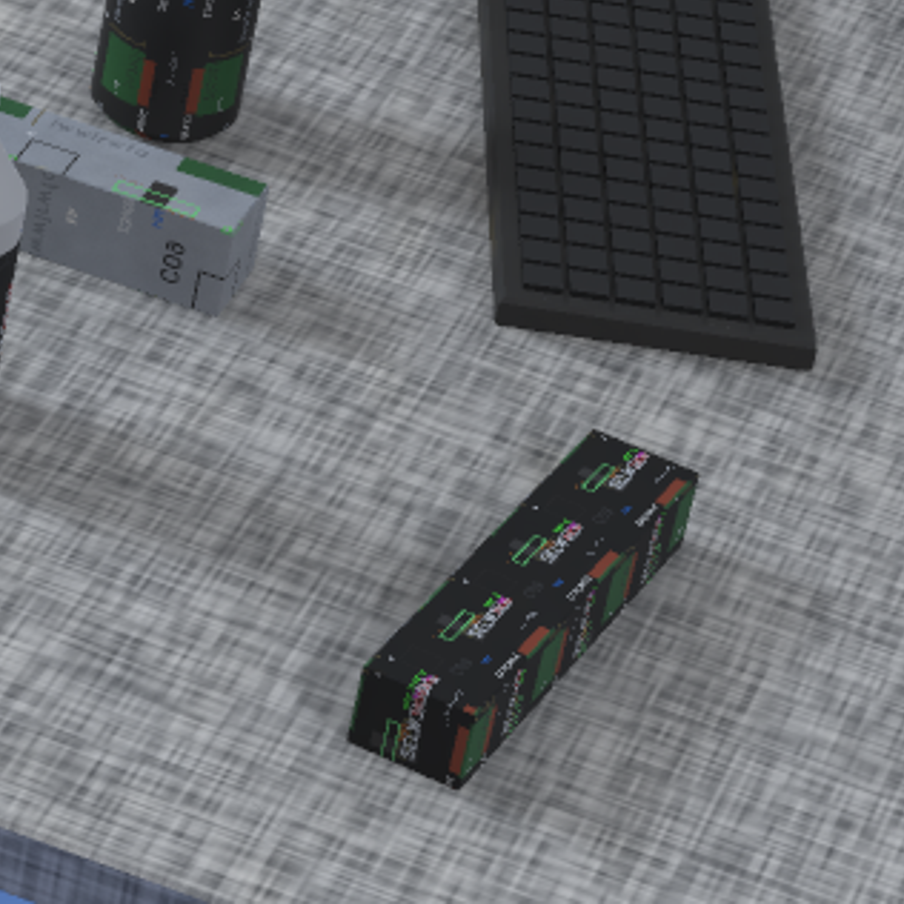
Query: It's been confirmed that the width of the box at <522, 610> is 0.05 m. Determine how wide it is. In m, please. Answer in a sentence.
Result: The span of the box at <522, 610> from edge to edge is 0.05 m.
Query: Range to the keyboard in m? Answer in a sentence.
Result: The range from the camera to the keyboard is 2.36 m.
